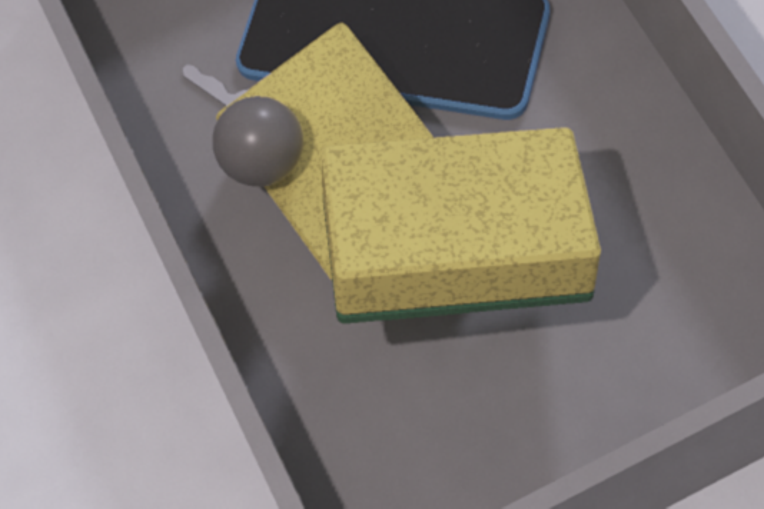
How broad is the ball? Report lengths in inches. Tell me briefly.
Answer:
About 1.5 inches.
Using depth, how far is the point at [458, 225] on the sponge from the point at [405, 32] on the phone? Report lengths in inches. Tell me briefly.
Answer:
The distance is about 6.8 inches.
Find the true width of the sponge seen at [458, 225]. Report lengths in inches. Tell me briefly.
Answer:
2.9 inches wide.
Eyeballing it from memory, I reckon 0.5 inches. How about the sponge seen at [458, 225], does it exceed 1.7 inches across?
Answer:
Yep
